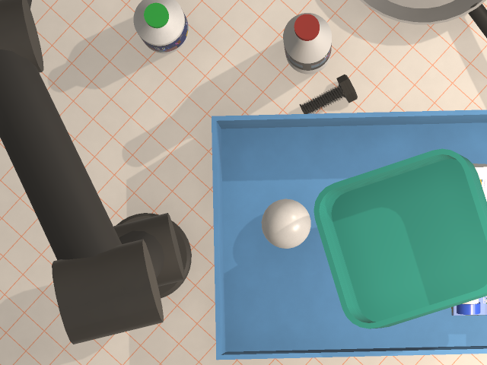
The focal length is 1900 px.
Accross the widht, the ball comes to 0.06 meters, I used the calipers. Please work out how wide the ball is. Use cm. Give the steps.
Physical span ≈ 6.0 cm, as given
There's nothing to calculate: the width is 6.0 cm.
